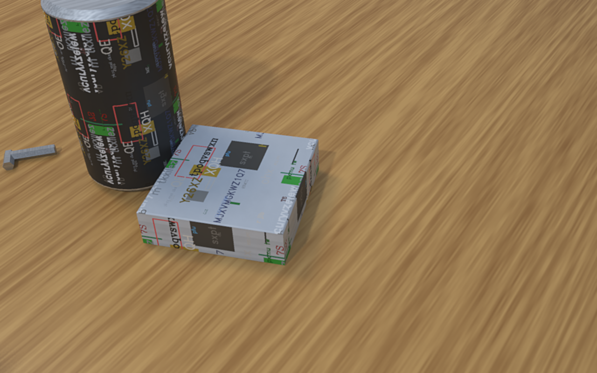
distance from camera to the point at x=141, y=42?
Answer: about 37.1 cm
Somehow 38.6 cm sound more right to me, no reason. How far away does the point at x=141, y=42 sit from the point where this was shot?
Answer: about 37.1 cm
